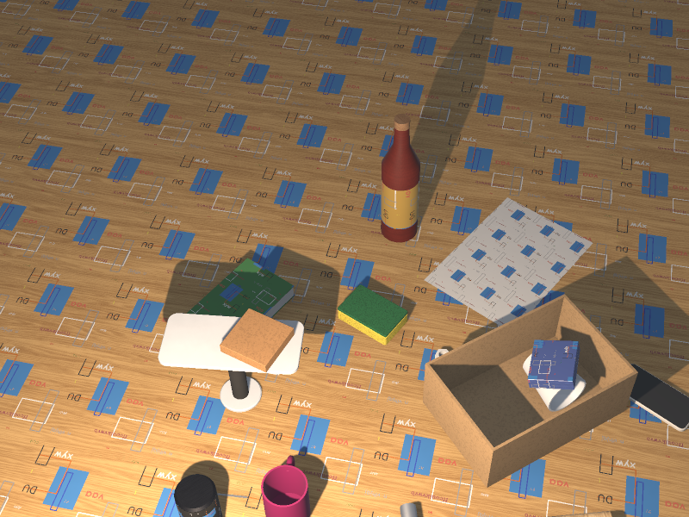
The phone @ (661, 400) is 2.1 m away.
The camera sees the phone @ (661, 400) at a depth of 2.1 m.
